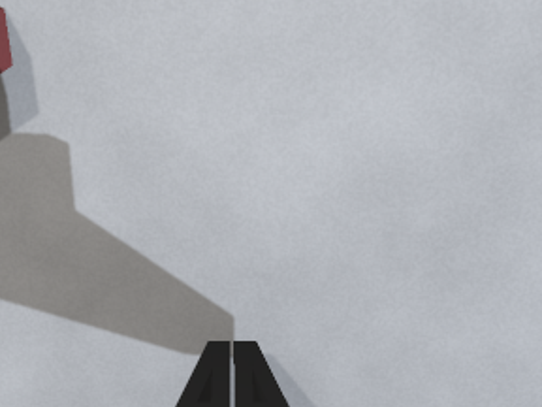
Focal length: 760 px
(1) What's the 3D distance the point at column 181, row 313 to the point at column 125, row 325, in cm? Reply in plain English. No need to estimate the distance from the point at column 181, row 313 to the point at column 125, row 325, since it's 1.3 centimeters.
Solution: 1.3 centimeters, going by the figure you gave.
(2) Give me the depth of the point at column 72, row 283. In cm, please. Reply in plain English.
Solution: That's 16.5 centimeters.
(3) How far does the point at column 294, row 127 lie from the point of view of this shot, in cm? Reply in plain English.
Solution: The depth is 15.2 centimeters.
